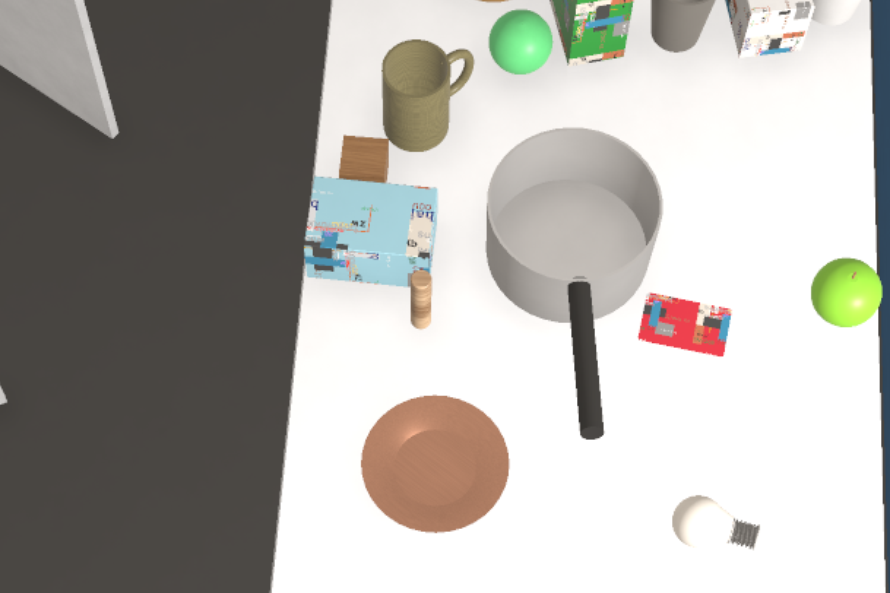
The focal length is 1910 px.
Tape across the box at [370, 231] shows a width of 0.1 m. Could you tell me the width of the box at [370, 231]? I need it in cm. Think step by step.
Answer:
True span ≈ 10.0 cm (as stated)
So the width is 10.0 cm.
